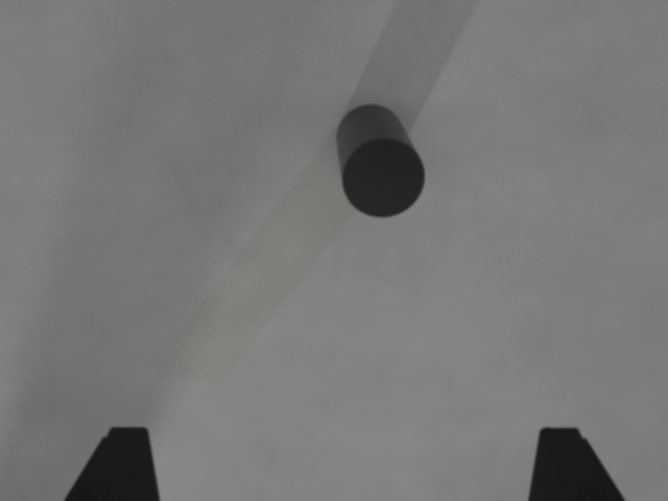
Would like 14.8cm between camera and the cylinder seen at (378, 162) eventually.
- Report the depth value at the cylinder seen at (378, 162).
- 19.4cm
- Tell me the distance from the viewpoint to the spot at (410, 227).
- 25.7cm
